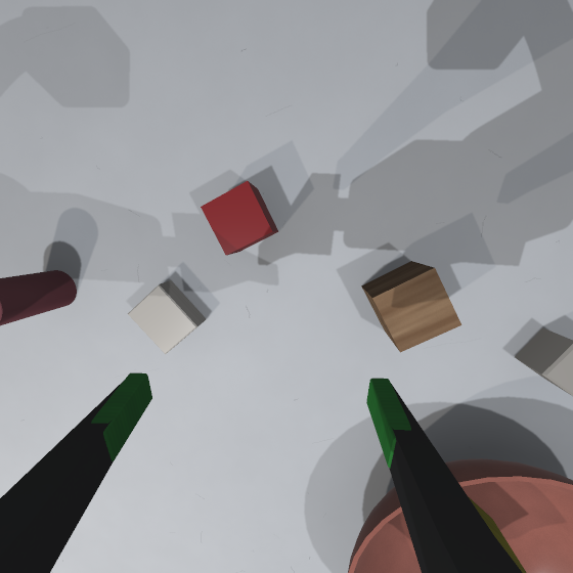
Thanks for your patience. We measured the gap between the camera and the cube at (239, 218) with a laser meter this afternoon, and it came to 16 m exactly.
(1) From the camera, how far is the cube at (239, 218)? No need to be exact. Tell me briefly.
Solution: It looks closer to 16 cm, so I'd double-check that 16 m.
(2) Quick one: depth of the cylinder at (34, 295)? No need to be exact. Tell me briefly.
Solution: Somewhere near 18 cm.
